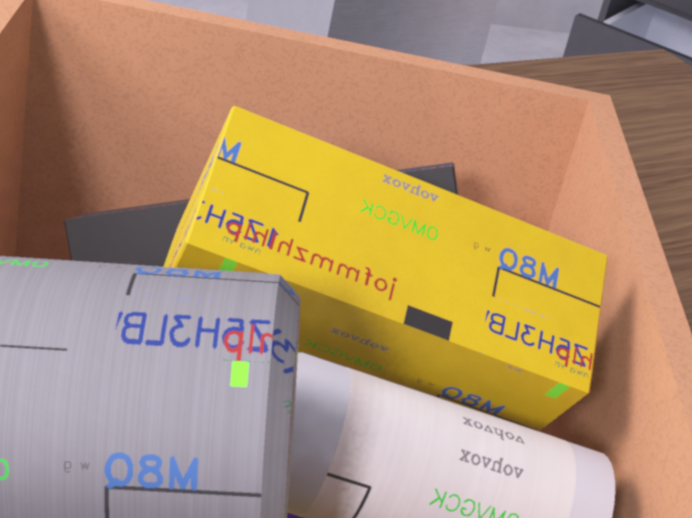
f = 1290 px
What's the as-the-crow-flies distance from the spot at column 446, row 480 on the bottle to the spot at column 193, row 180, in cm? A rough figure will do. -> 30 centimetres
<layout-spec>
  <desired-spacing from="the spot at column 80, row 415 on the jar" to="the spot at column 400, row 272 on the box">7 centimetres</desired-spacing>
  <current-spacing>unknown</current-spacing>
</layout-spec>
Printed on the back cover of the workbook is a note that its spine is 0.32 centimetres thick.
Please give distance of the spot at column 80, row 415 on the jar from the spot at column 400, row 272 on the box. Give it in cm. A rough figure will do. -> 16 centimetres
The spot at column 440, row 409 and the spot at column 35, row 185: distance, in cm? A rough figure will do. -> 32 centimetres
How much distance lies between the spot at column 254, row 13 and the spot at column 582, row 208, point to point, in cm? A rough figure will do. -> 137 centimetres
